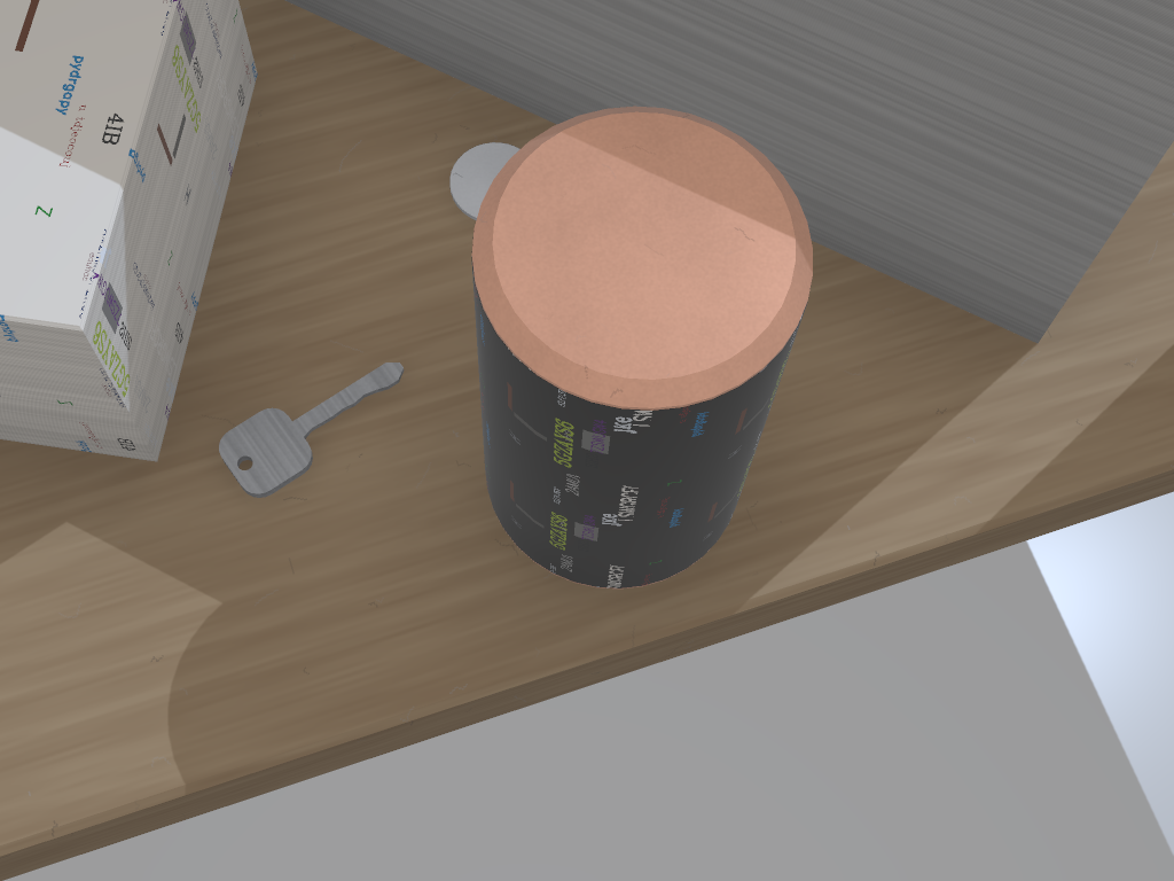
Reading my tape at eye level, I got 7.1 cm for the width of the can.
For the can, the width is 7.1 cm.
